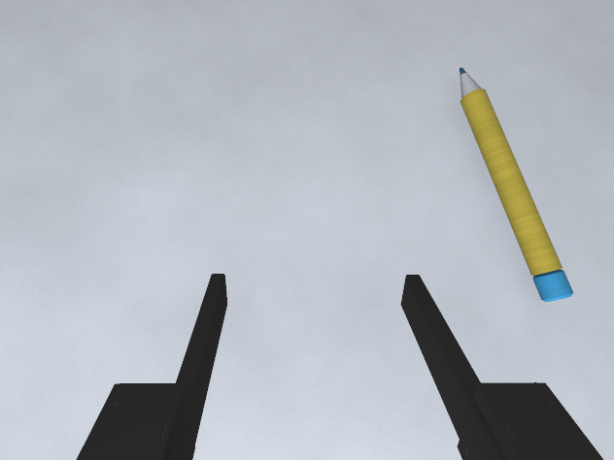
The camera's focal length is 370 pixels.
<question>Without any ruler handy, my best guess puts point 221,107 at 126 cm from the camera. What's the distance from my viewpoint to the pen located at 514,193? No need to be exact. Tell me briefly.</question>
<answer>Somewhere near 15 cm.</answer>
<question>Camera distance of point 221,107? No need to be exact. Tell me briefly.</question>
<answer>Roughly 15 cm.</answer>
